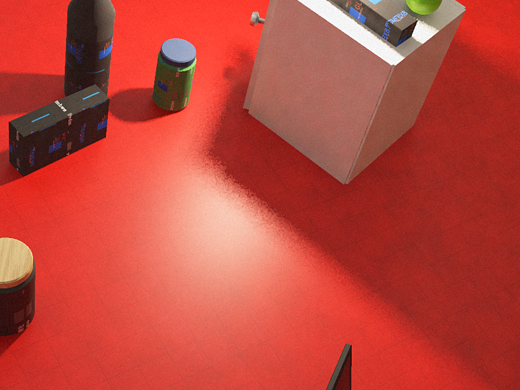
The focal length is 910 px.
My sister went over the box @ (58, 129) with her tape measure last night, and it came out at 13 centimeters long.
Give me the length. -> 13 centimeters
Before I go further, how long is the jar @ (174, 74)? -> 10 centimeters
